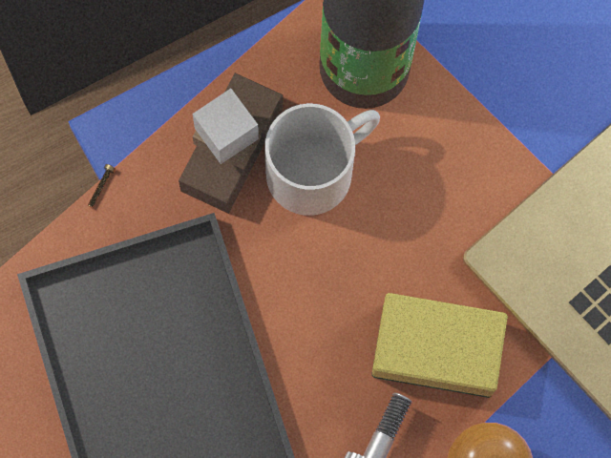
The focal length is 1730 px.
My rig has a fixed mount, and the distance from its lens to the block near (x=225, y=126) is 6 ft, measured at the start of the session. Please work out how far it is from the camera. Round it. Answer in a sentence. The distance between the lens and the block near (x=225, y=126) is 6 ft.
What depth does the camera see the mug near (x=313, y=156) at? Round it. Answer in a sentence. The mug near (x=313, y=156) has a depth from the camera of 6 ft.
